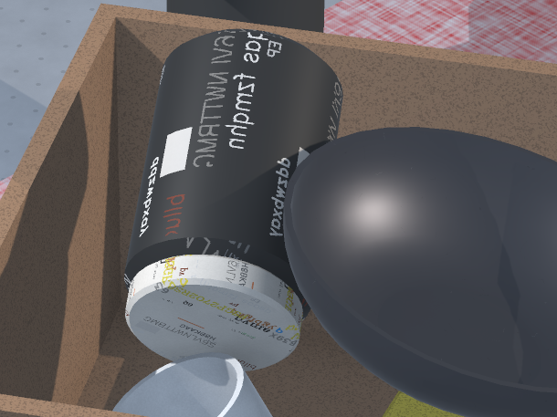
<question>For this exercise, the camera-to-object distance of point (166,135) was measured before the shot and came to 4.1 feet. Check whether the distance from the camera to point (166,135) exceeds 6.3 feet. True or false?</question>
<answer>false</answer>
